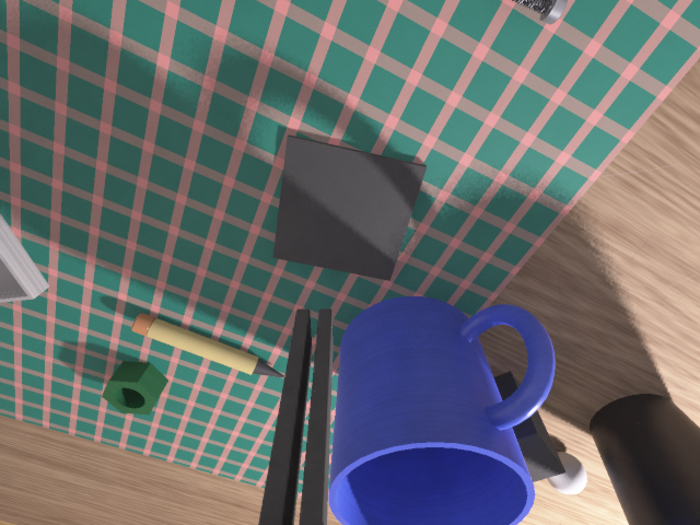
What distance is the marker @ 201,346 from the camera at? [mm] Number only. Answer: 227
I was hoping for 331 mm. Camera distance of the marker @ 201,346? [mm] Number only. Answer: 227
